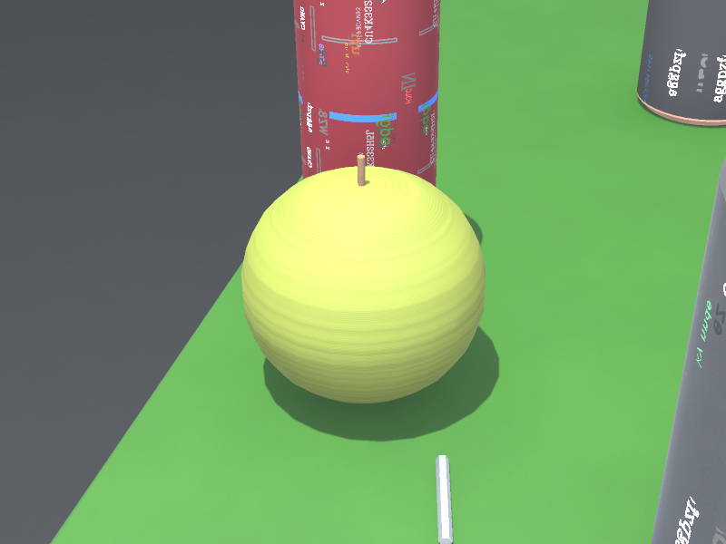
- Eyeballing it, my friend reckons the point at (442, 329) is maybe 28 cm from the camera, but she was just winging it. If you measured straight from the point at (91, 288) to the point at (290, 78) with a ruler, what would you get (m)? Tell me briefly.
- They're about 0.795 metres apart.
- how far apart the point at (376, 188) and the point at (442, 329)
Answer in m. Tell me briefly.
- Just about 0.051 metres.
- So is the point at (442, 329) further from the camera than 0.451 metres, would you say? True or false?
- False
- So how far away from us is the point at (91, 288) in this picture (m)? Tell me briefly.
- 1.538 metres or so.
